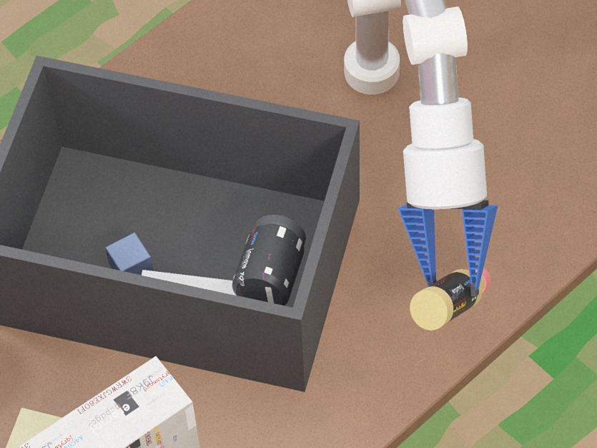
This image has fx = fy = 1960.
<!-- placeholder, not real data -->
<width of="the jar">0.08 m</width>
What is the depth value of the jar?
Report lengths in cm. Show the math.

True size ≈ 6.3 cm
Edge pixels: (244, 250), (298, 268)
Size in the image = sqrt((298 - 244)^2 + (268 - 250)^2) = 57 px
Depth = focal length * true size / size in the image = 1960 * 6.3 / 57 = 216.6 cm
